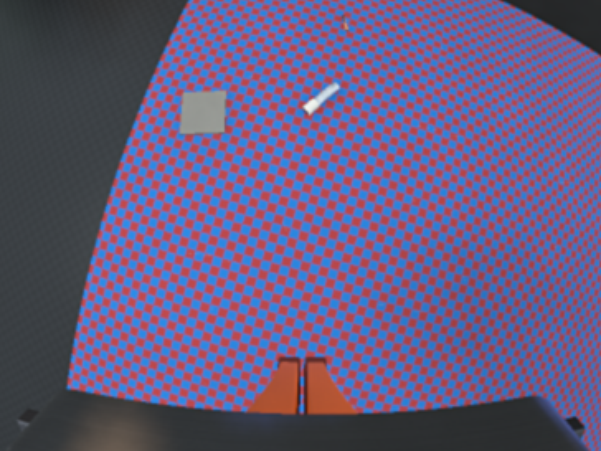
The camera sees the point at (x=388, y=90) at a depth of 39.2 cm.
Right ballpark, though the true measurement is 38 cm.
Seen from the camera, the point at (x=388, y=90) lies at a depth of 38 cm.
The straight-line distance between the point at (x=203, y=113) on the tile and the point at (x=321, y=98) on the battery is 11.6 cm.
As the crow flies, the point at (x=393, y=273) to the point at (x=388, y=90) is 18.8 cm.
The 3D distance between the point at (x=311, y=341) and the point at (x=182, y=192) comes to 18.6 cm.
